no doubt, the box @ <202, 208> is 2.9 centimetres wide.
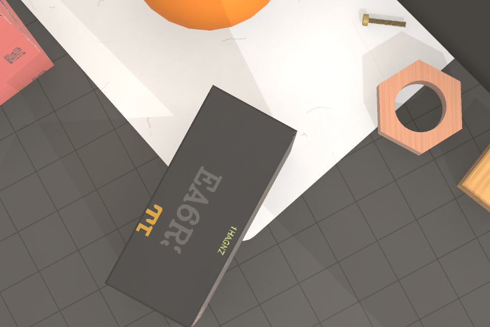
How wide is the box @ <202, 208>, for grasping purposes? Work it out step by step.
Actual size = 2.9 cm, as given
There's nothing to calculate: the width is 2.9 cm.
